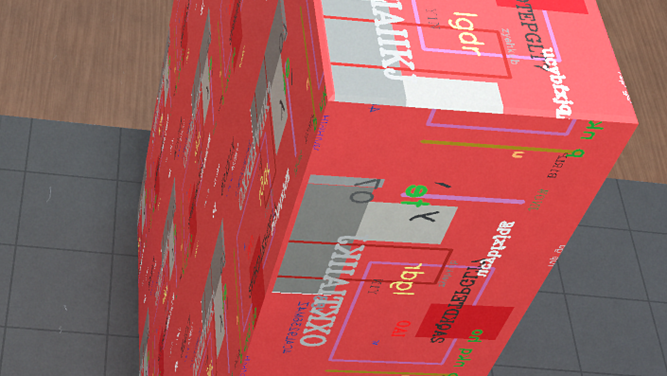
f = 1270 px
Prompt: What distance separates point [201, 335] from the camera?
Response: 31.9 cm

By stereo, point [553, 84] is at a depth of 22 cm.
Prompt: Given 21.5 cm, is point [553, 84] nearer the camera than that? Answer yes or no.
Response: No

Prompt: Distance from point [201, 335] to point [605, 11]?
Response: 201.2 cm

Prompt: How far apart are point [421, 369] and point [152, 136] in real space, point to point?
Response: 23.7 cm

